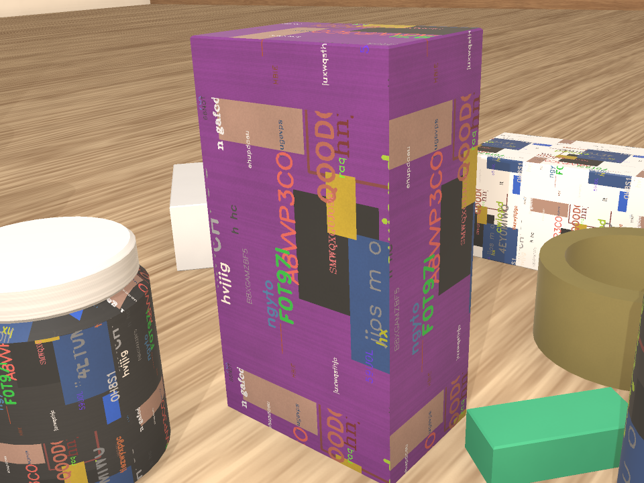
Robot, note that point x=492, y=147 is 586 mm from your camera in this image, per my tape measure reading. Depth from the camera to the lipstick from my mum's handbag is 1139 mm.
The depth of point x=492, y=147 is 586 mm.
